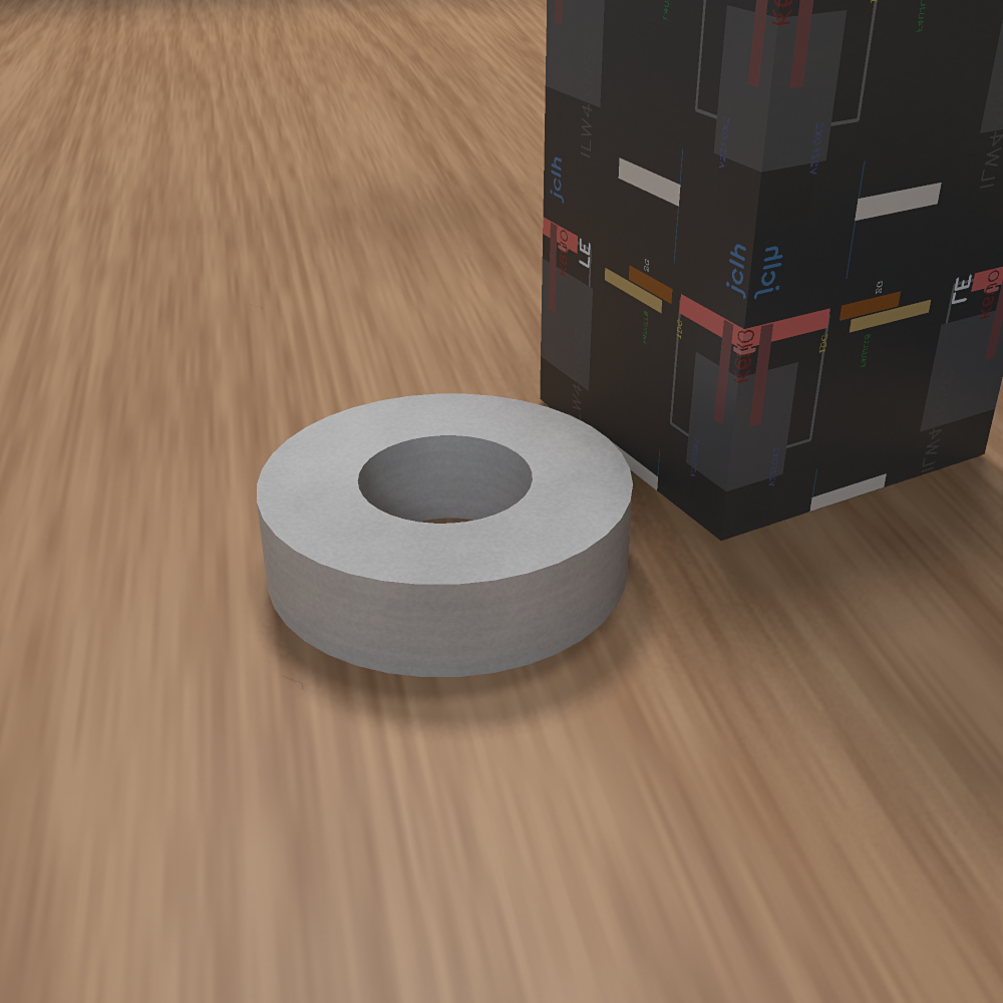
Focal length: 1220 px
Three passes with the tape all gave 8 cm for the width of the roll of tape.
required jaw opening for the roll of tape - 8 cm
